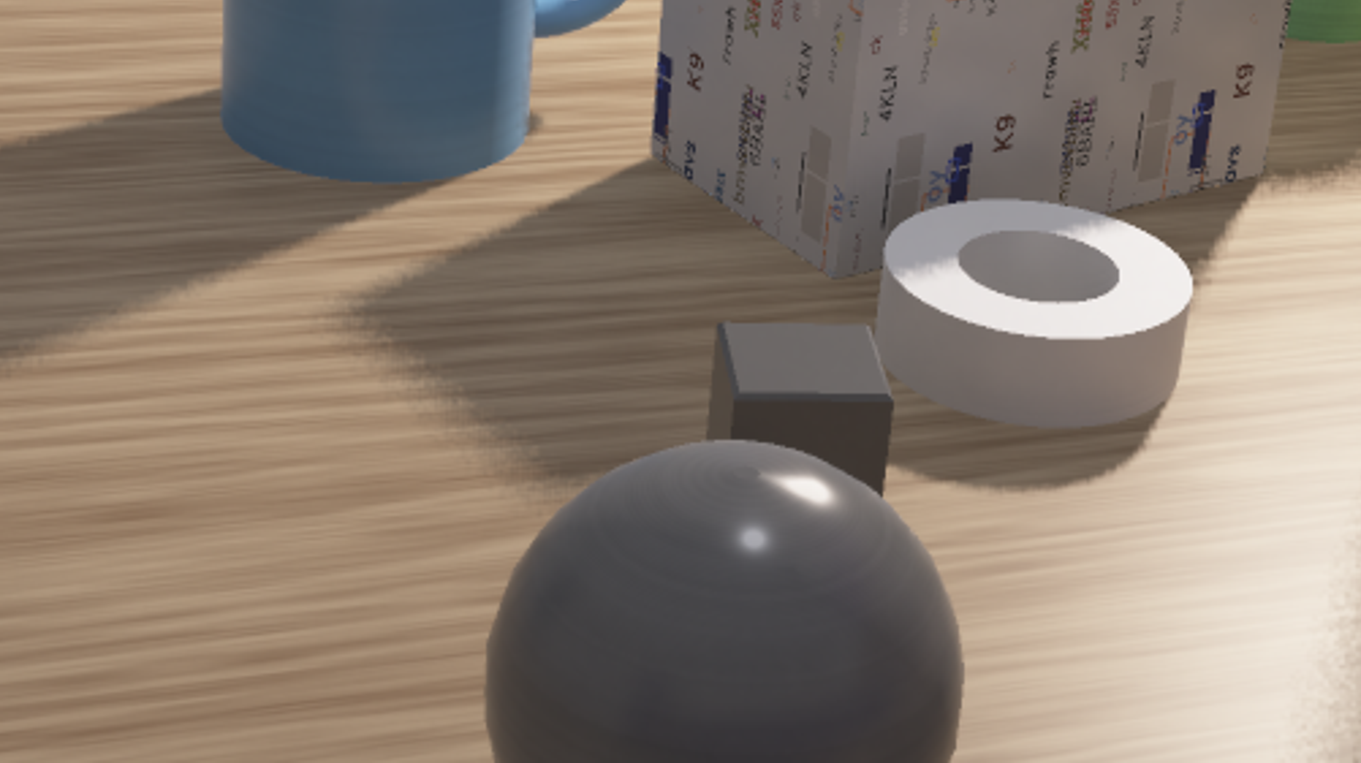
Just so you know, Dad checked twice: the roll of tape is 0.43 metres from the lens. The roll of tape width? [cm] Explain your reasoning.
Depth ≈ 43.0 cm (from the question)
Edge pixels: (881, 292), (1182, 335)
Span in pixels = sqrt((1182 - 881)^2 + (335 - 292)^2) = 304 px
Focal length ≈ 3060 px
True span = depth * span in pixels / focal length = 43.0 * 304 / 3060 = 4.3 cm
